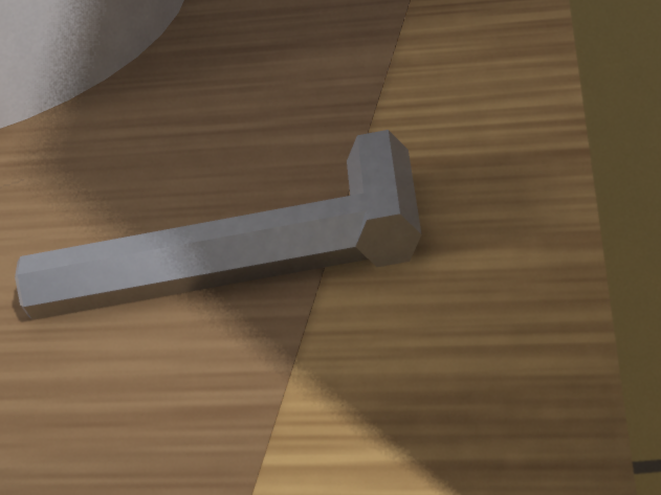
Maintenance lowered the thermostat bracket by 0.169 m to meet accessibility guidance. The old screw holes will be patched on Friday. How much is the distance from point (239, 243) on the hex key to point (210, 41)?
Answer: 0.075 m
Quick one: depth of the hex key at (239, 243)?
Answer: 0.254 m
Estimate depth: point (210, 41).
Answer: 0.32 m
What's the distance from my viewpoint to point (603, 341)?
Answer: 0.233 m
